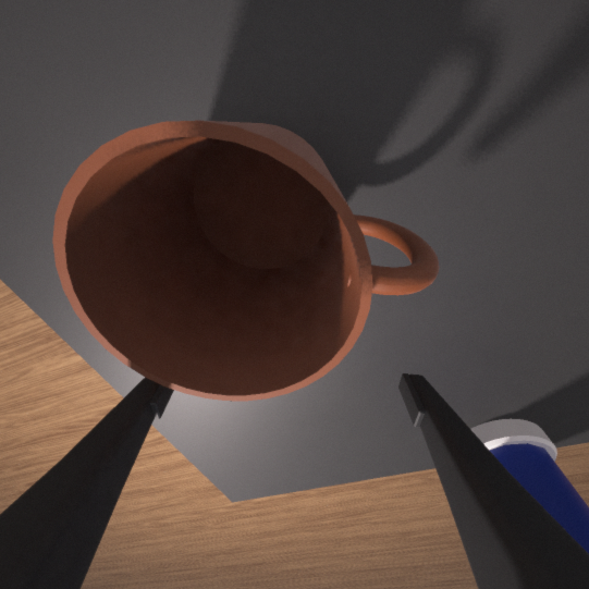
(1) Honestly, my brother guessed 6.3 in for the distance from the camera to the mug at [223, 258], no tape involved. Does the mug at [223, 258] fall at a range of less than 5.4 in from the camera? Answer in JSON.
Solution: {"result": false}
